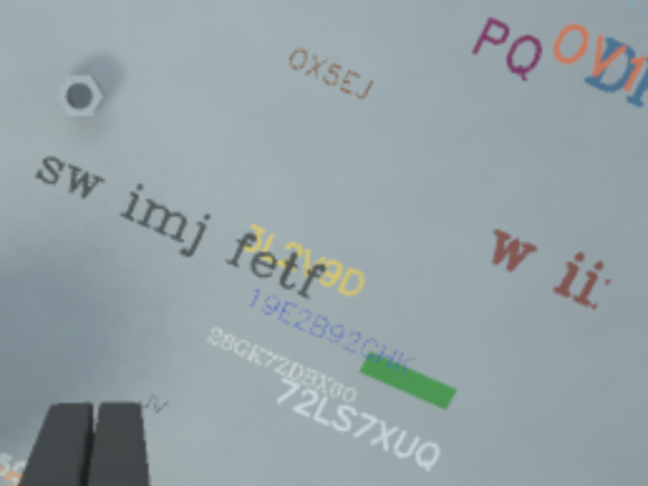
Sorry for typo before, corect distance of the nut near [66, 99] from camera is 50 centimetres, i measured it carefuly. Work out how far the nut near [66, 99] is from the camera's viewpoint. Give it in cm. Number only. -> 50
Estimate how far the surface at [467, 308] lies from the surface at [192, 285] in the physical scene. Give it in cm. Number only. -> 16
